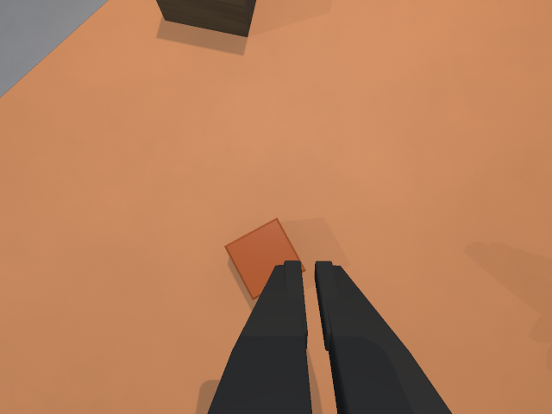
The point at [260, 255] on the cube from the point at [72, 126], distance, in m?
about 0.16 m
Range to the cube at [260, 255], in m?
about 0.195 m
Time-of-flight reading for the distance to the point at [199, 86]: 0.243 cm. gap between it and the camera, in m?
It looks closer to 0.243 m, so I'd double-check that 0.243 cm.
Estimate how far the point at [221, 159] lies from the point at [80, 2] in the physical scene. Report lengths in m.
about 0.155 m
